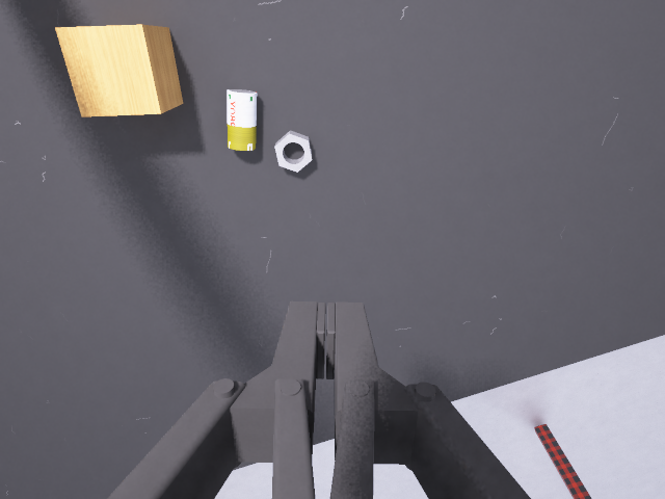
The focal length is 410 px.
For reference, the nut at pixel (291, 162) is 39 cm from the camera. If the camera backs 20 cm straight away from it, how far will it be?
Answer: 59 cm
